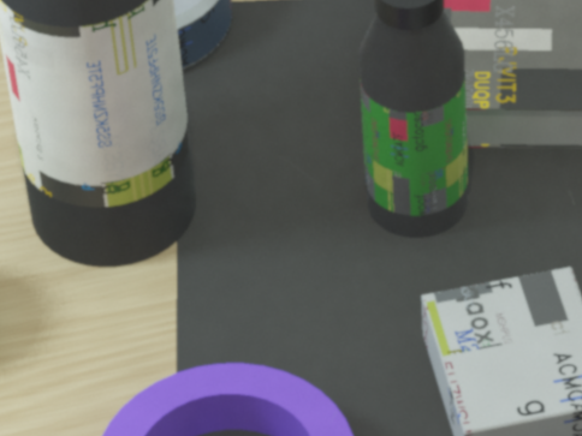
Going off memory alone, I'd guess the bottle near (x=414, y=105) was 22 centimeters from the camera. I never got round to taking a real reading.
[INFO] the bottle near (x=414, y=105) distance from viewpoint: 141 centimeters
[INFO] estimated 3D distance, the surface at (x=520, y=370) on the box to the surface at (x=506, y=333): 2 centimeters
